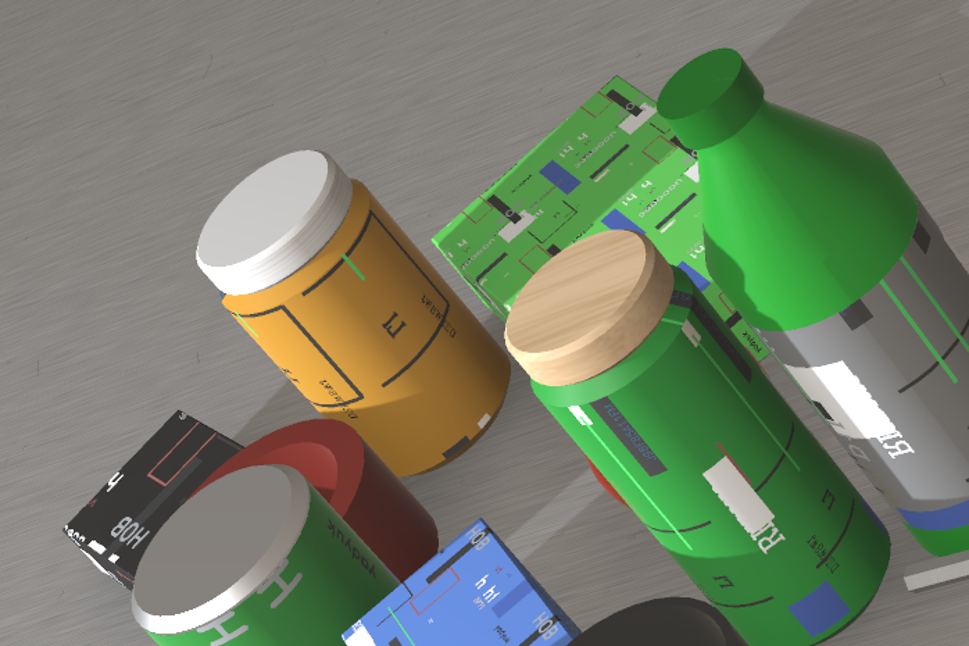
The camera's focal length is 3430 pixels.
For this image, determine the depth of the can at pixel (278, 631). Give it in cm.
about 113.6 cm
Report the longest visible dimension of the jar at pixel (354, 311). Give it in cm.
about 13.3 cm
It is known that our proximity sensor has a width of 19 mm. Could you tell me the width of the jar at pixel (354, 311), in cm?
about 6.9 cm
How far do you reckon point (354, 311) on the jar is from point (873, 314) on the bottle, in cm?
about 29.4 cm
